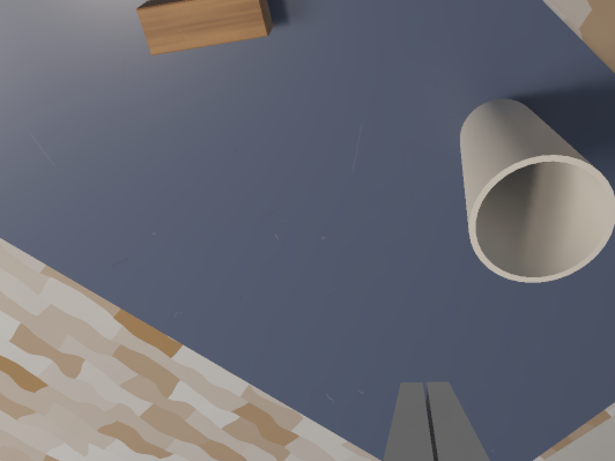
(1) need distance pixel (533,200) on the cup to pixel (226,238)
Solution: ~0.189 m
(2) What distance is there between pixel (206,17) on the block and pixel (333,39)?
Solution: ~0.067 m
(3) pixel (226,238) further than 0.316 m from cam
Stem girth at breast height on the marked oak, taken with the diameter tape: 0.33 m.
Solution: Yes
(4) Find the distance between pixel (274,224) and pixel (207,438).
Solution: ~0.199 m
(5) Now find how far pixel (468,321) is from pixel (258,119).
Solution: ~0.198 m
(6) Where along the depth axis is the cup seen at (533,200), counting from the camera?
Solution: ~0.342 m
